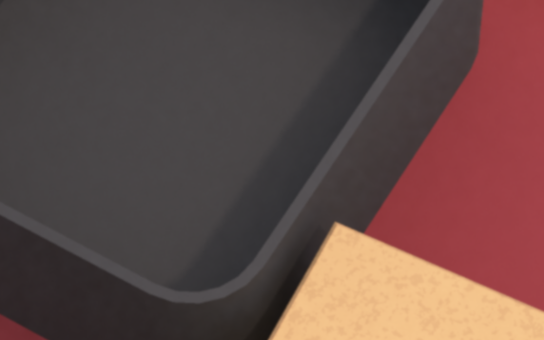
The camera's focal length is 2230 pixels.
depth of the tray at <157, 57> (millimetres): 447
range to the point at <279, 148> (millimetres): 436
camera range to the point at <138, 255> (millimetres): 424
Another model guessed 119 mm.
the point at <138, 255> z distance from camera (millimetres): 424
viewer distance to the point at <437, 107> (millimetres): 437
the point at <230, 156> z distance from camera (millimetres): 435
